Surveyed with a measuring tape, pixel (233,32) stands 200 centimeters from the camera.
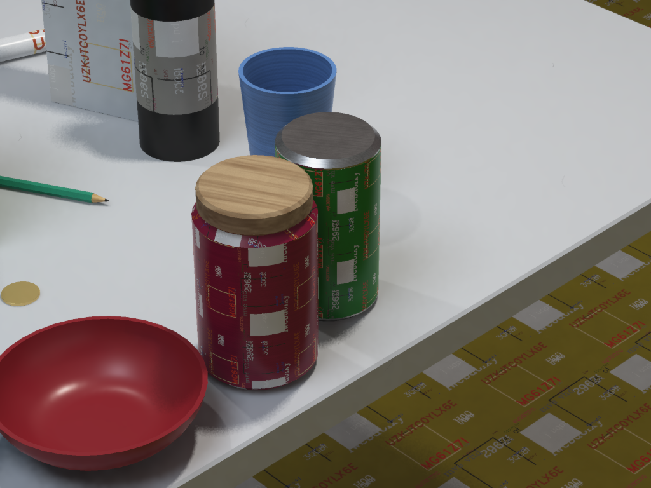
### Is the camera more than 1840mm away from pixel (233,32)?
yes

